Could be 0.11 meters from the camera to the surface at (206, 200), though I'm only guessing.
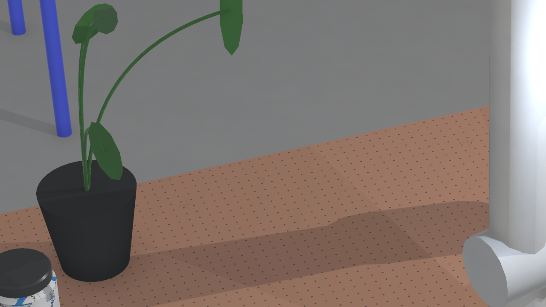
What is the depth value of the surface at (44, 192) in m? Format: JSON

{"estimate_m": 2.31}

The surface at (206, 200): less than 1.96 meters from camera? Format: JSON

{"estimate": false}

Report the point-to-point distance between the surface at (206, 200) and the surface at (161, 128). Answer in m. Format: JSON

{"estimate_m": 1.35}

